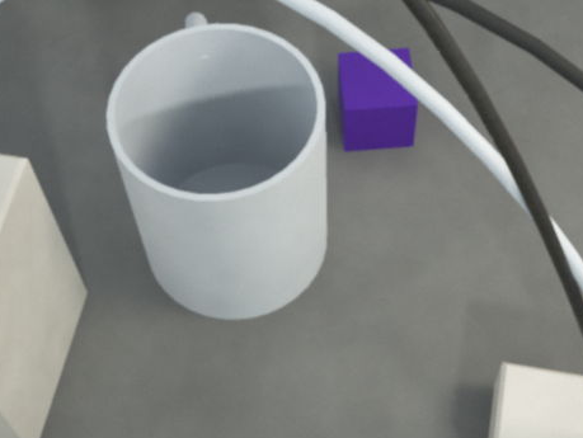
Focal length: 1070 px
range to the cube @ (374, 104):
0.534 meters.
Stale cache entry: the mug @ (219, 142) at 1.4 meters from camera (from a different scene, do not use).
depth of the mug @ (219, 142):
0.541 meters.
